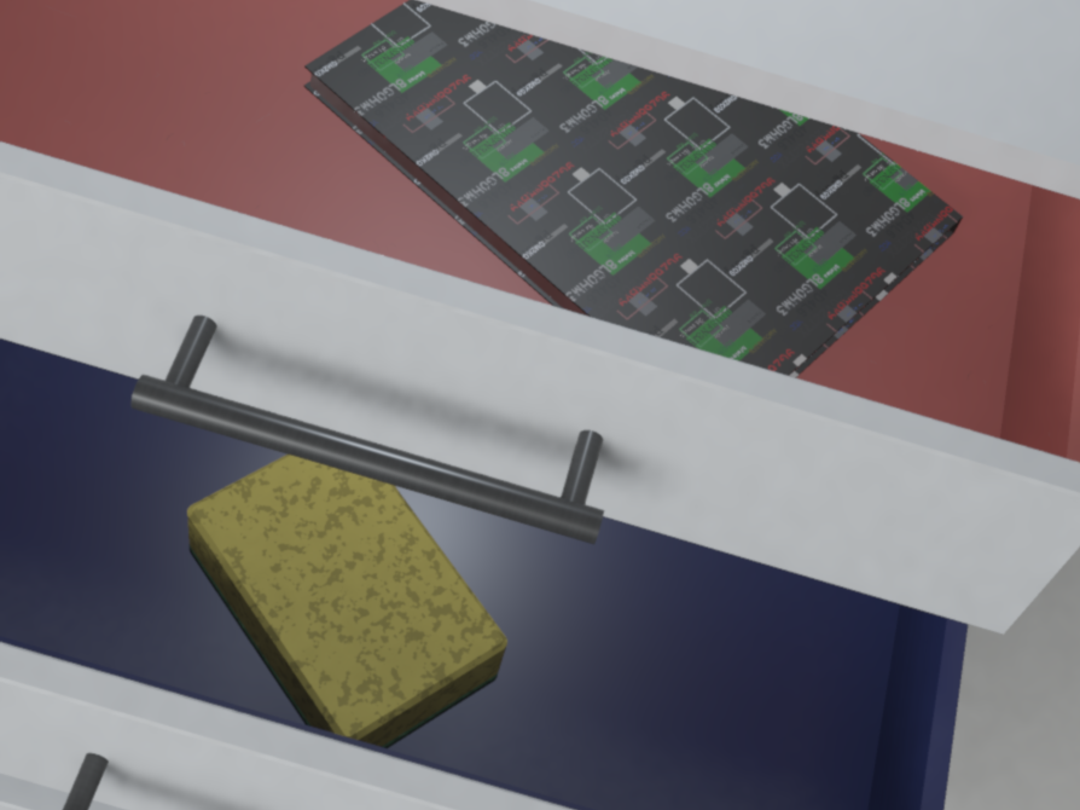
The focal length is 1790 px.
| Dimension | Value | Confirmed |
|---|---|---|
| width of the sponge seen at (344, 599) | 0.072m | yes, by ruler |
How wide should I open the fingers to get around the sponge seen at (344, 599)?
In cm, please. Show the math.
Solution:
True span ≈ 7.2 cm (given)
There's nothing to calculate: the width is 7.2 cm.
